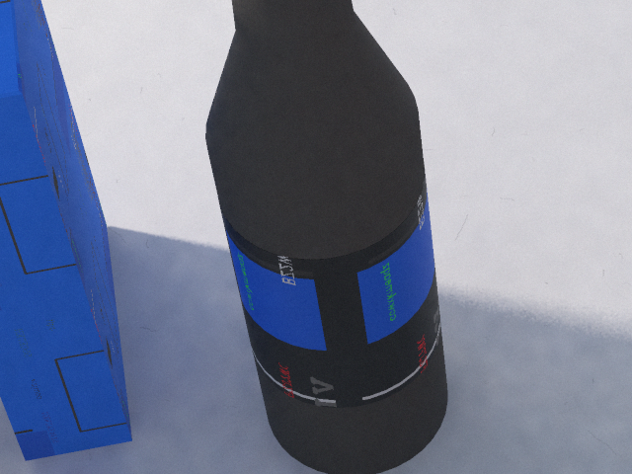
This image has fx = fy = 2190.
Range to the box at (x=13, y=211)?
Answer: approximately 62.1 centimeters
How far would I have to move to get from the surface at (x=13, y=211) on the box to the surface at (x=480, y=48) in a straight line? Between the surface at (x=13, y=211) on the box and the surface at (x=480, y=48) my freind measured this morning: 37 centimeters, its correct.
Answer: 37 centimeters
